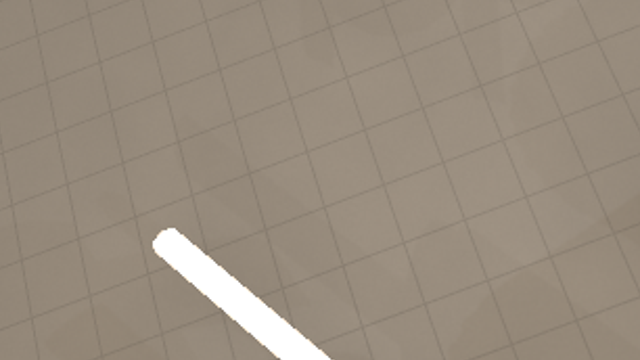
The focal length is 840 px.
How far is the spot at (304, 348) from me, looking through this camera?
The depth is 158 millimetres.
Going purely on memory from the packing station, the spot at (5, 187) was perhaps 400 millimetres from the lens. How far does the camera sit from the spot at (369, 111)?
Roughly 185 millimetres.
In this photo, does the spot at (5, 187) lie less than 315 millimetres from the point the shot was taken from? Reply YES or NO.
YES
